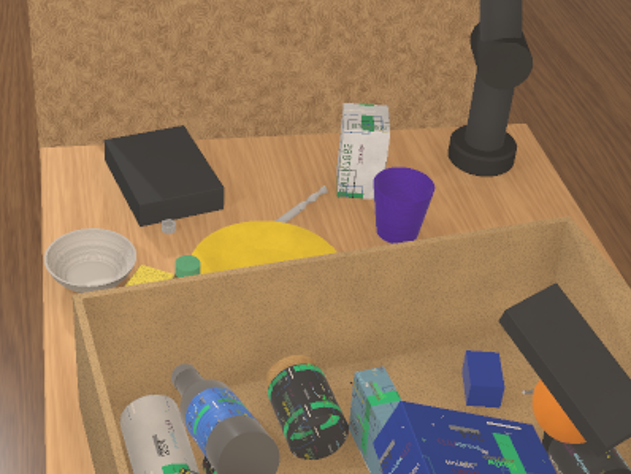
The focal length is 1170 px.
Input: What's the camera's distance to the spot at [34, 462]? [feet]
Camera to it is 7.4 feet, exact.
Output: 7.4 feet
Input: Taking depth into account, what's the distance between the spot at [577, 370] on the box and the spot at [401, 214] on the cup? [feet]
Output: 1.5 feet
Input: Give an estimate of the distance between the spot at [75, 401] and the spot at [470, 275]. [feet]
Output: 1.7 feet
